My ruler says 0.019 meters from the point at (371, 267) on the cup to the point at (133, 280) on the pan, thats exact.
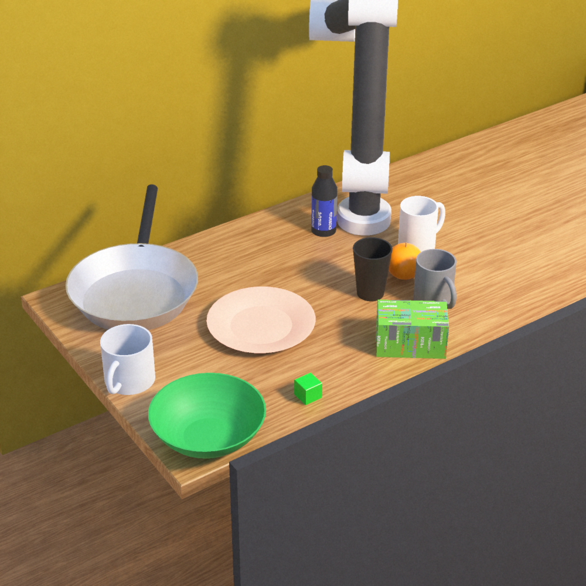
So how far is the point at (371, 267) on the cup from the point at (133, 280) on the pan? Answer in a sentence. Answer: 0.019 meters can't be right. It looks like about 0.45 meters.
